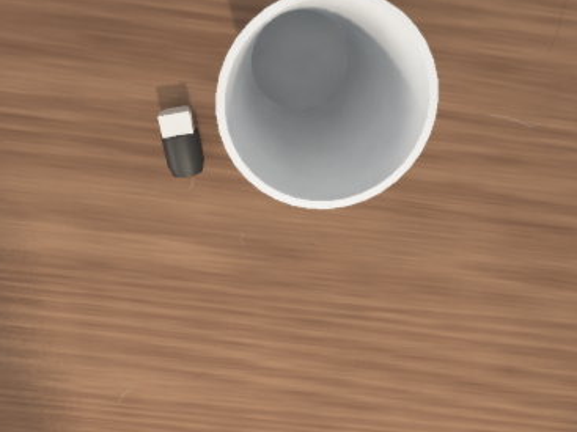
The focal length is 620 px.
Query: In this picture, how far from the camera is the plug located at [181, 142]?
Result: 12.6 inches
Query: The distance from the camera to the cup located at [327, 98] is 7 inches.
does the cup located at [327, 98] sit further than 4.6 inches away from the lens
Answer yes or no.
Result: Yes
